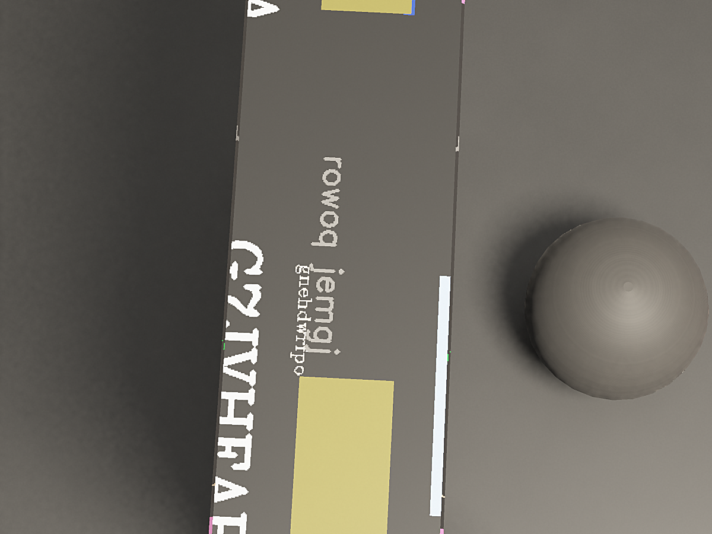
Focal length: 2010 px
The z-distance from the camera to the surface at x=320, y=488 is 46.9 cm.
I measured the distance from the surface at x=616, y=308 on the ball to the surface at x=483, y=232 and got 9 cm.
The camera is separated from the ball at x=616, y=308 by 70 cm.
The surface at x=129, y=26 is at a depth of 79.6 cm.
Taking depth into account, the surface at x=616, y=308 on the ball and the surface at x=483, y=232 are 9 cm apart.
